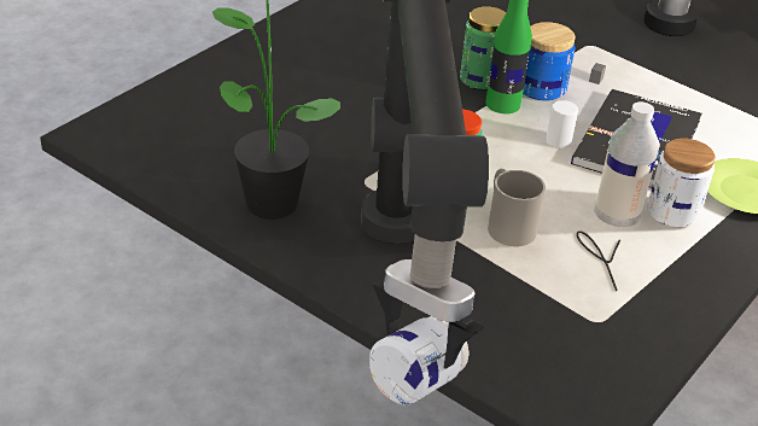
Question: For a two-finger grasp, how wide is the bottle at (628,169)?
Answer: about 7 centimetres

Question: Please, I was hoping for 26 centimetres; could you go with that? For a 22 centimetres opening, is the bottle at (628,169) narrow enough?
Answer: yes

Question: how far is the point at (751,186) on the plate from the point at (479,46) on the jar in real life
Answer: about 50 centimetres

